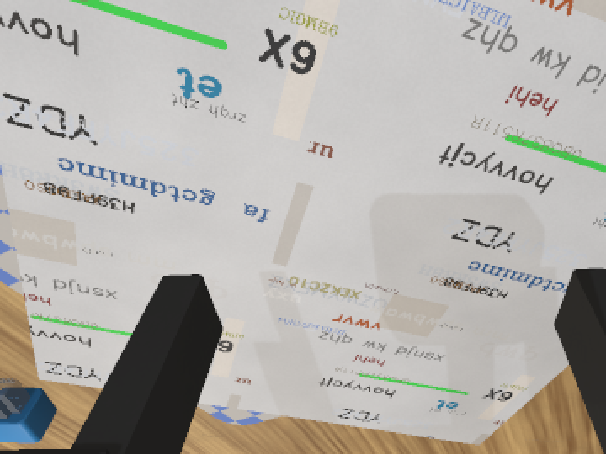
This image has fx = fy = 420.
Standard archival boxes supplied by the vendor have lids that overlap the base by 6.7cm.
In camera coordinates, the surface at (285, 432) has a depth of 23.7cm.
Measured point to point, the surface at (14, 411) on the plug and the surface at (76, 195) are 12.4cm apart.
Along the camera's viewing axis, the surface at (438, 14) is 8.3cm out.
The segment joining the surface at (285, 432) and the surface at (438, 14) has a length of 21.6cm.
